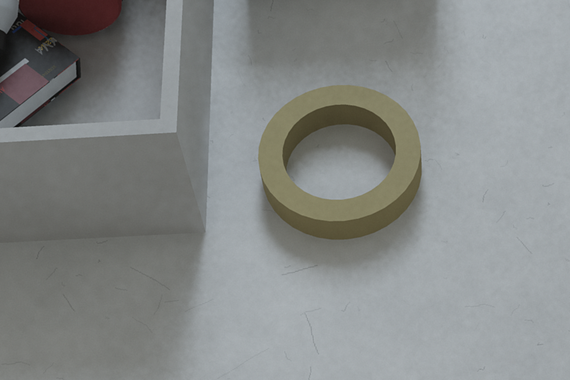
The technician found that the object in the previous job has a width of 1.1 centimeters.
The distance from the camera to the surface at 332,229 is 101.9 centimeters.
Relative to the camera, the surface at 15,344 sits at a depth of 101.3 centimeters.
